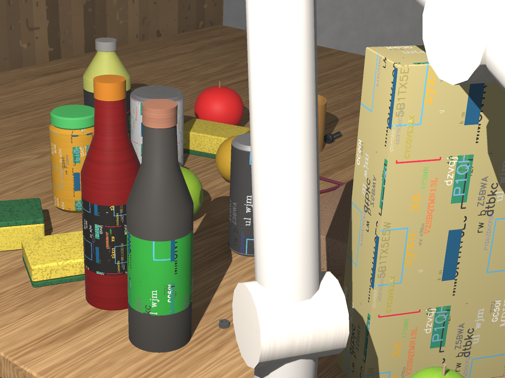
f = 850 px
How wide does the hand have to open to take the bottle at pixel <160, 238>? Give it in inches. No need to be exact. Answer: about 2 inches
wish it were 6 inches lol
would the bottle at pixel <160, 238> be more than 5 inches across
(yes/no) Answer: no
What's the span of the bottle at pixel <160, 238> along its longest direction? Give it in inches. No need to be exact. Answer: about 9 inches
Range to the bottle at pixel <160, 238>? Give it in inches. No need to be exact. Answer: about 29 inches
